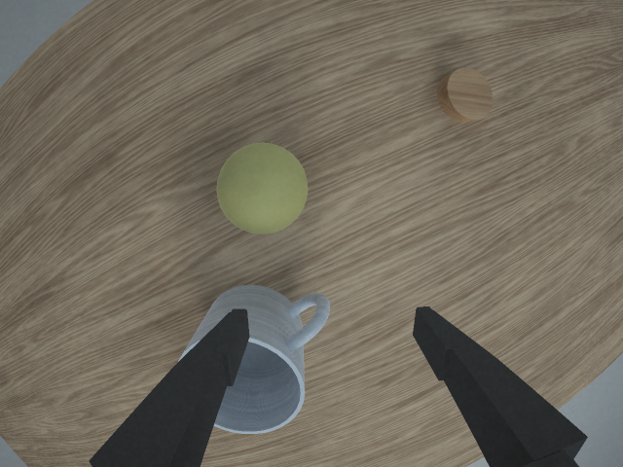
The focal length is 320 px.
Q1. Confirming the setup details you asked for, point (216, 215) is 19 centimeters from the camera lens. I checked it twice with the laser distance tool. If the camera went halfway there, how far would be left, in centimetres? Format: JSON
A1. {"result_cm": 9.5}

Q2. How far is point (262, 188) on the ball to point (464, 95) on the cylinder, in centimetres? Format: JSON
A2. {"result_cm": 13.5}

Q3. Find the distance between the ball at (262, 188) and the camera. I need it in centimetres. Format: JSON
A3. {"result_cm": 14}

